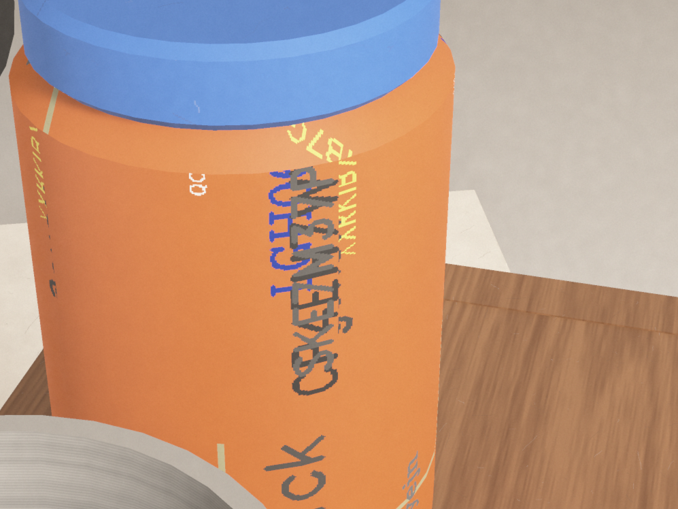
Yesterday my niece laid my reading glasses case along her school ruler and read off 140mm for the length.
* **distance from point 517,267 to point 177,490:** 2660mm.
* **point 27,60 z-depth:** 263mm.
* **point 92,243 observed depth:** 253mm.
